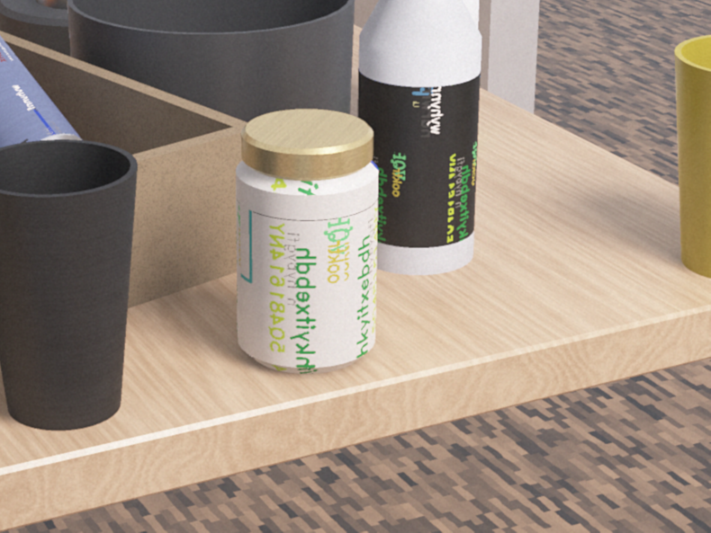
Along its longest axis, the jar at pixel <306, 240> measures 0.121 m.
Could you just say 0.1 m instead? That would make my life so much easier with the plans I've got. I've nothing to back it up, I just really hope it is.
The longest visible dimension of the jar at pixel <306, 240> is 0.121 m.
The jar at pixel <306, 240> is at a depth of 0.853 m.
